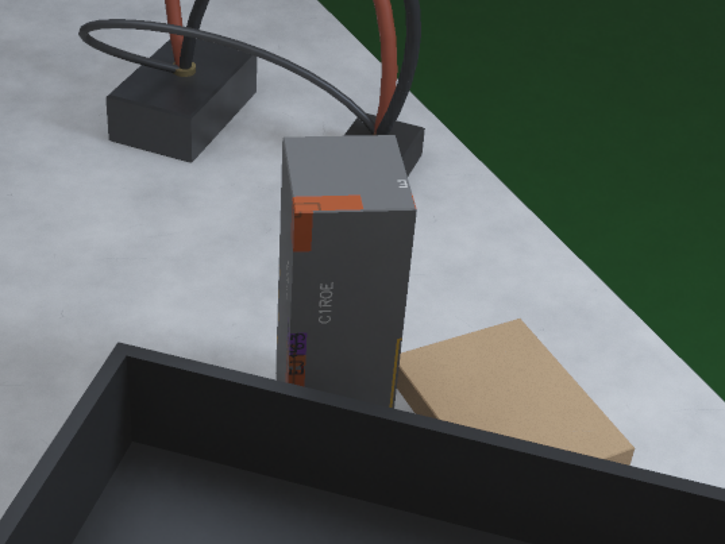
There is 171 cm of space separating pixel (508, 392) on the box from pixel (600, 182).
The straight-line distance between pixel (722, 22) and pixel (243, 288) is 244 cm.
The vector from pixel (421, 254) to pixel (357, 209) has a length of 29 cm.
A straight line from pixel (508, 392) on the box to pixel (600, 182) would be 171 cm long.
